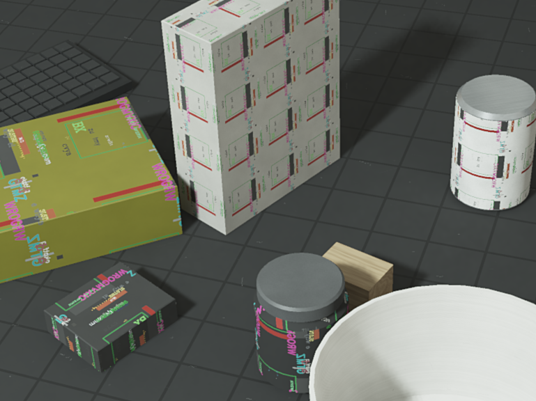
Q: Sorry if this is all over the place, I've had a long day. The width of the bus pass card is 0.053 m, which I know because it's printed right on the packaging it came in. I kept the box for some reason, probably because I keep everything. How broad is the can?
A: 0.072 m.
